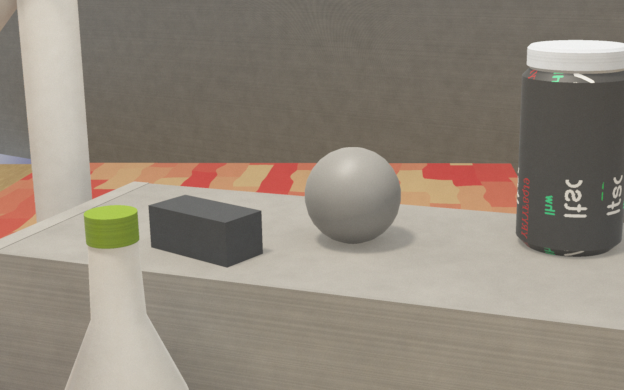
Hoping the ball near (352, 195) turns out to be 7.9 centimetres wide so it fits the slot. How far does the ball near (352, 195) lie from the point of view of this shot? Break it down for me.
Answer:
Actual span ≈ 6.4 cm
Opposite edges: (304, 195), (400, 195)
Apparent span = 400 - 304 = 96 px
Focal length ≈ 910 px
Depth = focal length × actual span / apparent span = 910 × 6.4 / 96 = 60.7 cm
